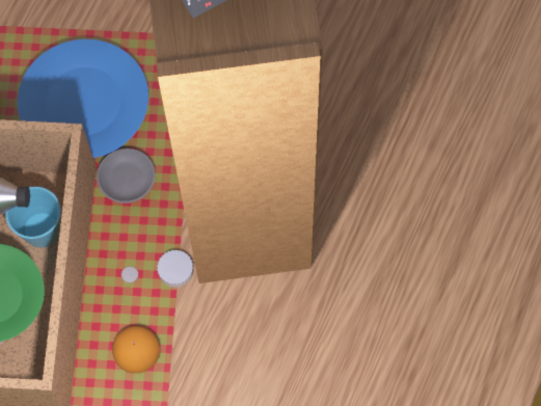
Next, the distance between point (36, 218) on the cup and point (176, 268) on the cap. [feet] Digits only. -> 0.7
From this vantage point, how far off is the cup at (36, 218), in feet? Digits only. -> 7.3
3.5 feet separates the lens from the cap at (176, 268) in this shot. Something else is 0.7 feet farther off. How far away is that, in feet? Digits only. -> 4.2
